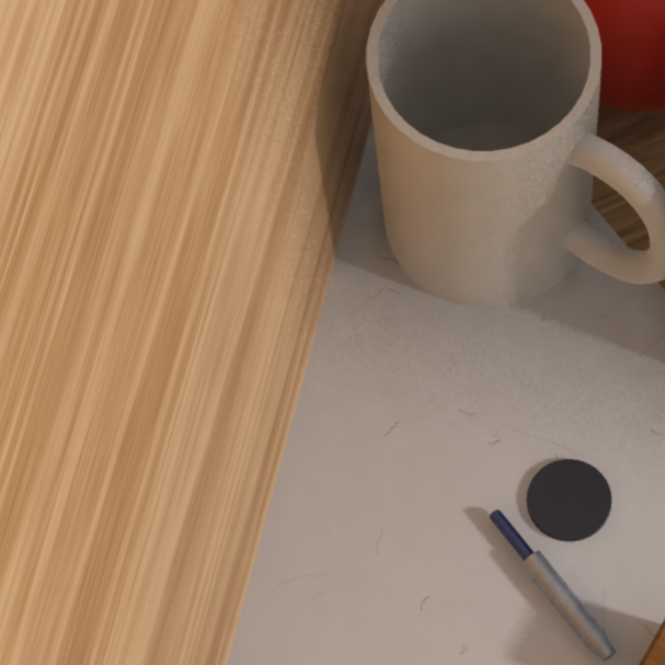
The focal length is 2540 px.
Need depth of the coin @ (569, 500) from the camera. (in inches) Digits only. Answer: 30.1
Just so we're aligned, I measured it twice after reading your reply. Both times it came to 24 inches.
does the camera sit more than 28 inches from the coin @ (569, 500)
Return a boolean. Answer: False
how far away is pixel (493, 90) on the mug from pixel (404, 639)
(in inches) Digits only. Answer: 5.4
